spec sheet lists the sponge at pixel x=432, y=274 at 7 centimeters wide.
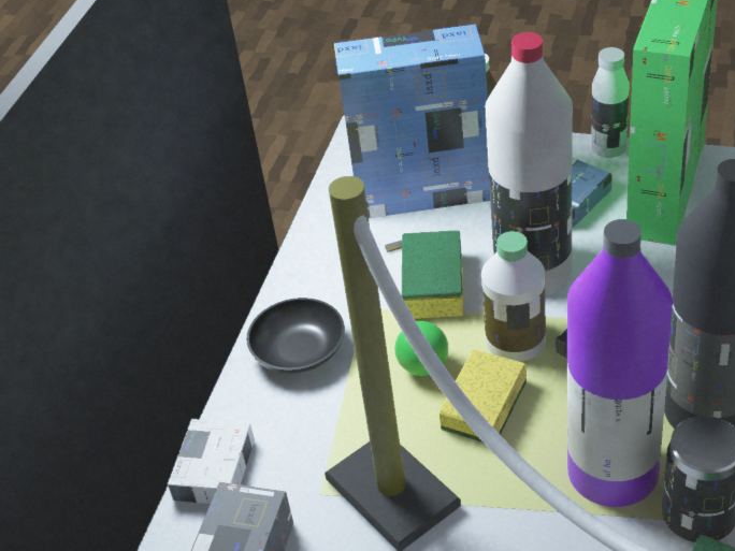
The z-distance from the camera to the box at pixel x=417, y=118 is 156 centimeters.
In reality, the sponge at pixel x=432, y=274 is 7 centimeters wide.
